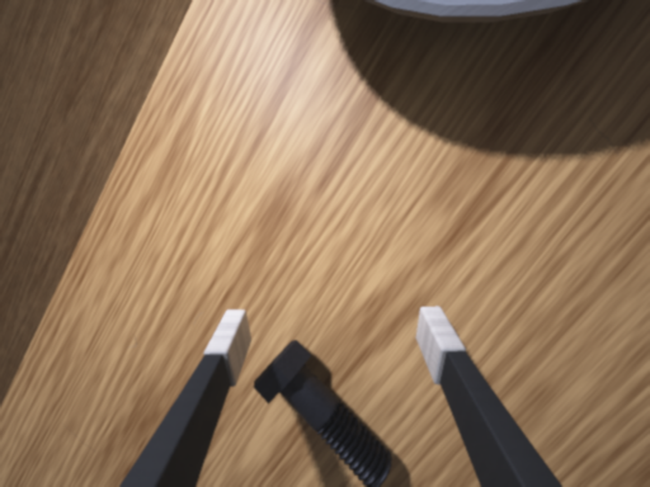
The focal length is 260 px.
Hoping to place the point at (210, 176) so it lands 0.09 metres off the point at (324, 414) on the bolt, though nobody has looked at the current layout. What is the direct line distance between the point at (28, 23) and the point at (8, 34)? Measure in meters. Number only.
0.14
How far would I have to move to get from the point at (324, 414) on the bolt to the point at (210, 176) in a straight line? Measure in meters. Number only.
0.12
